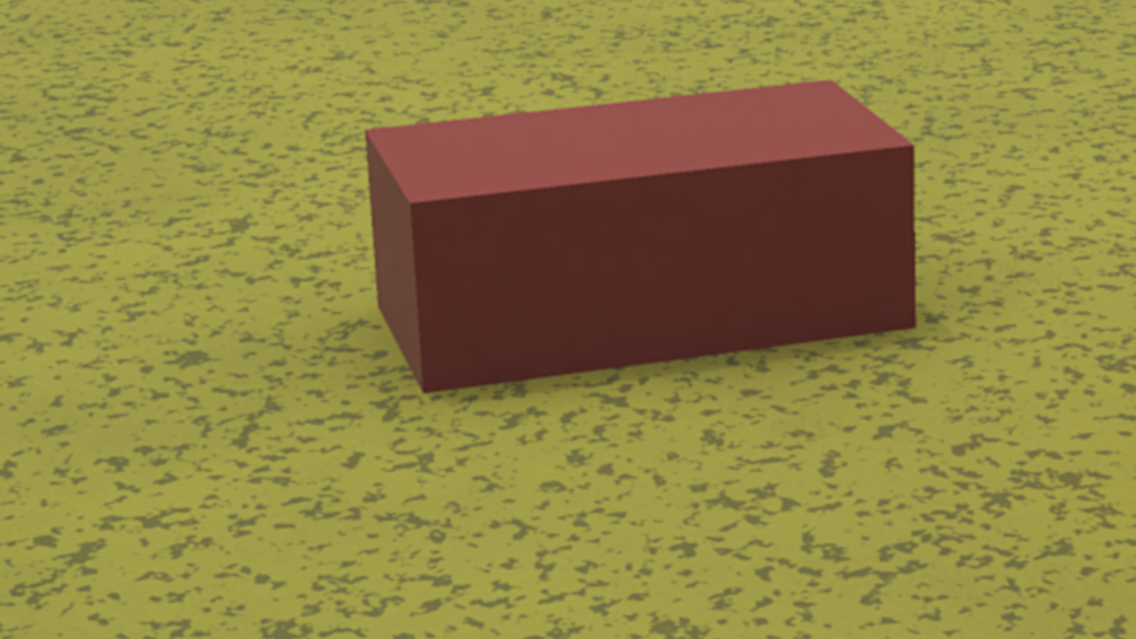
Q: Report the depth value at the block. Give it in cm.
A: roughly 34.4 centimetres
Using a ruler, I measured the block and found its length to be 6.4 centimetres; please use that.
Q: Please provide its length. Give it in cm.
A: 6.4 centimetres
